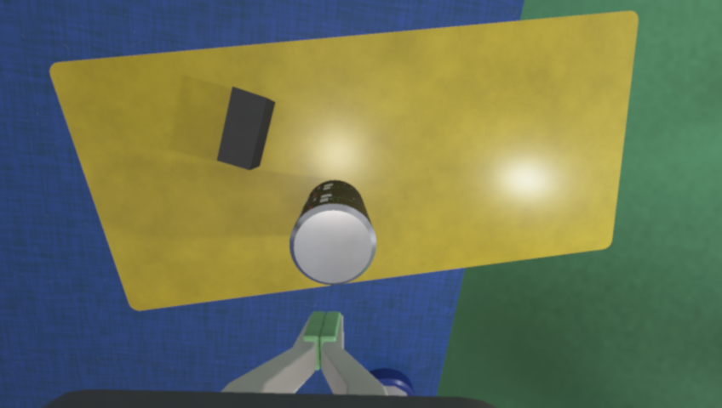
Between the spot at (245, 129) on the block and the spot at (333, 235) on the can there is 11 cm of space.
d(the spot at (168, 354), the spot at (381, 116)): 30.7 cm
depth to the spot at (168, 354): 28 cm
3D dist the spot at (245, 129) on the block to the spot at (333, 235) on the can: 11 cm
